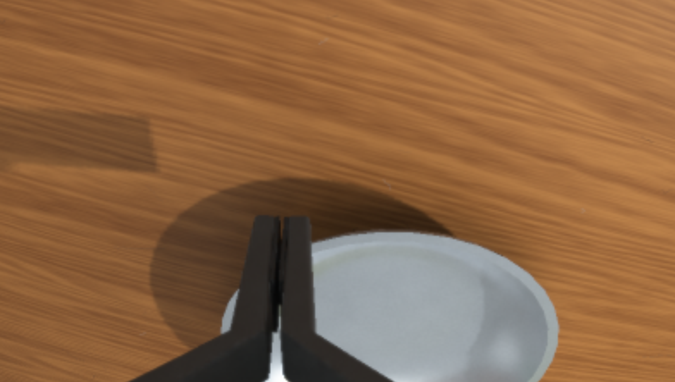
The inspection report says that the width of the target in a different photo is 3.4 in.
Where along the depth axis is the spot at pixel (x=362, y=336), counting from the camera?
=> 8.4 in
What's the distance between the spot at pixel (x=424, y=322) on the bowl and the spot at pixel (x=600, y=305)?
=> 2.2 in
